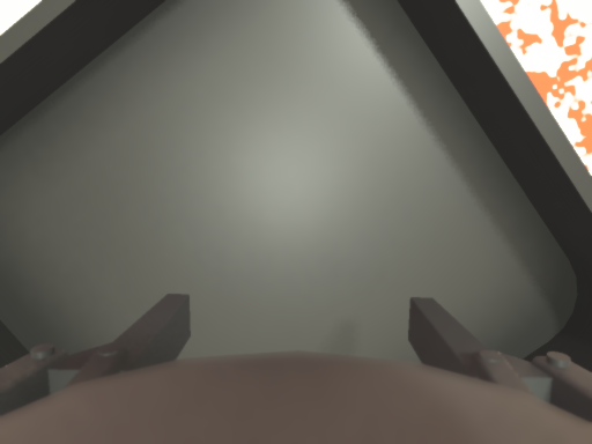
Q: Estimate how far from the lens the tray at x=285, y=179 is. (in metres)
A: 0.19
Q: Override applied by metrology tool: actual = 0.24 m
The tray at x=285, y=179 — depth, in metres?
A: 0.24
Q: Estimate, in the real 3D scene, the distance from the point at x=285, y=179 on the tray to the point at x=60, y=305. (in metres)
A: 0.156
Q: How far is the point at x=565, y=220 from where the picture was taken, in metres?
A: 0.22
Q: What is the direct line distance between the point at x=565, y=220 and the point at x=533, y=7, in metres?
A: 0.12
